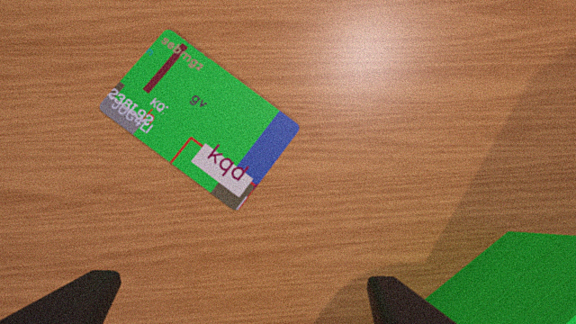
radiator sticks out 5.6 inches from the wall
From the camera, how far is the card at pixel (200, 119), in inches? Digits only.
7.5

